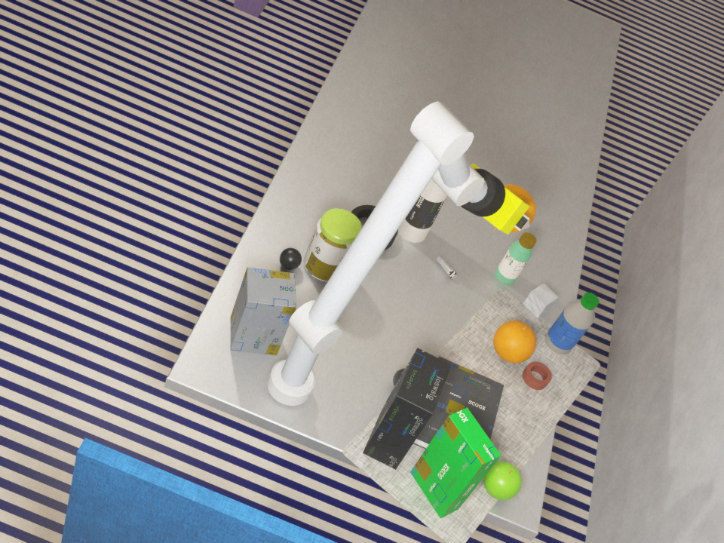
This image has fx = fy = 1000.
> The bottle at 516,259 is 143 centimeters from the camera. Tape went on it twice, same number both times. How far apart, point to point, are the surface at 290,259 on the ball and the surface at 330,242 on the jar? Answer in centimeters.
7 centimeters
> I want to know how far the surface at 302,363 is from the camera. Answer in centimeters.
117 centimeters
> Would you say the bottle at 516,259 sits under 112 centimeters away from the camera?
no
